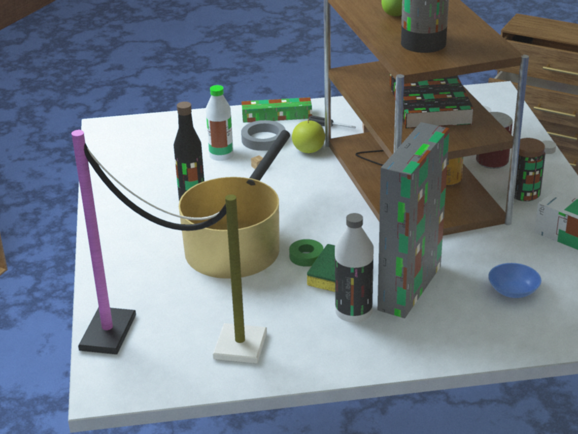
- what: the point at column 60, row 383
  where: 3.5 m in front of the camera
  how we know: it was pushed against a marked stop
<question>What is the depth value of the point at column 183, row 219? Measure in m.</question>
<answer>Roughly 2.31 m</answer>
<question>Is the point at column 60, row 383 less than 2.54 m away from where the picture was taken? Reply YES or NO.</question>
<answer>NO</answer>
